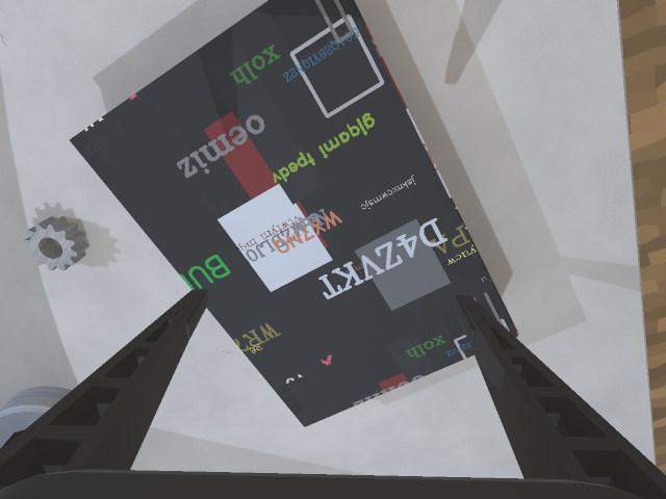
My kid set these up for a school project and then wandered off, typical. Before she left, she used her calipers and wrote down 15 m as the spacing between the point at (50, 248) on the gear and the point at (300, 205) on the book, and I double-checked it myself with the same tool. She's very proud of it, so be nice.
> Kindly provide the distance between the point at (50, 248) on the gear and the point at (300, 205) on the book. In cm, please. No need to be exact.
About 15 cm, going by the photo. Is 15 m a typo?
